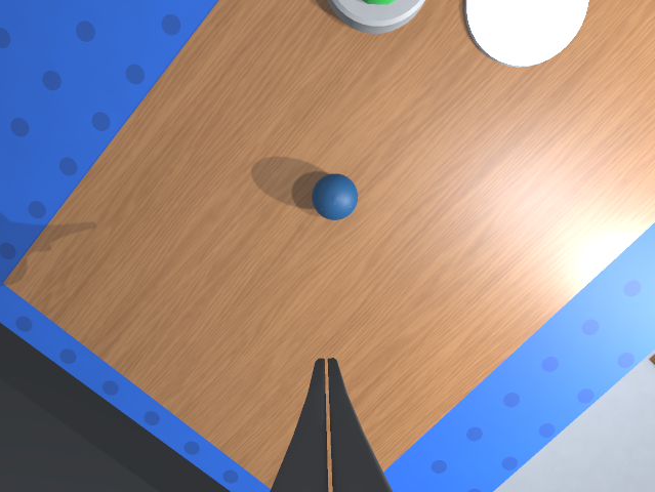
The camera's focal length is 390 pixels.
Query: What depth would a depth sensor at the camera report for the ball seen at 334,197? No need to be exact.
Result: 31 cm
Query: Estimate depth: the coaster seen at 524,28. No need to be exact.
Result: 32 cm
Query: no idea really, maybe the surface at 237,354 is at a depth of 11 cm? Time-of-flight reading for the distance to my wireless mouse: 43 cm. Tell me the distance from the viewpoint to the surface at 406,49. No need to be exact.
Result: 33 cm
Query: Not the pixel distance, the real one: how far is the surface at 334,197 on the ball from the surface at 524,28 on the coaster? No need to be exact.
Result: 21 cm
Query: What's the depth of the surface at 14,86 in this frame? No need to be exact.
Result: 34 cm
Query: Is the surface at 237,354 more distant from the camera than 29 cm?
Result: Yes
